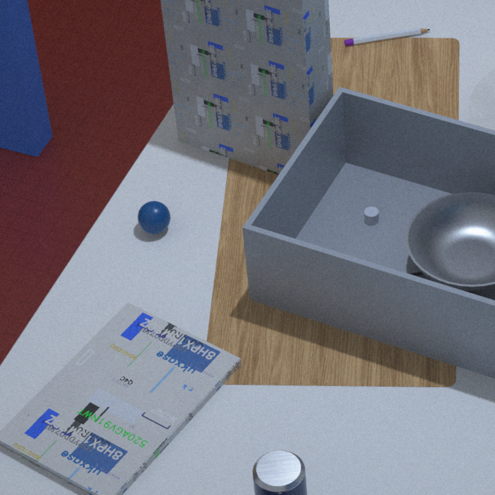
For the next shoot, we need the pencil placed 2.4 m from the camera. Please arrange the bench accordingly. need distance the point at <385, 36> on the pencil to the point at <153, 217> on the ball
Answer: ~0.45 m
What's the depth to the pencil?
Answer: ~2.72 m
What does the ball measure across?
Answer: ~0.04 m
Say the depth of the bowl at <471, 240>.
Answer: ~2.45 m
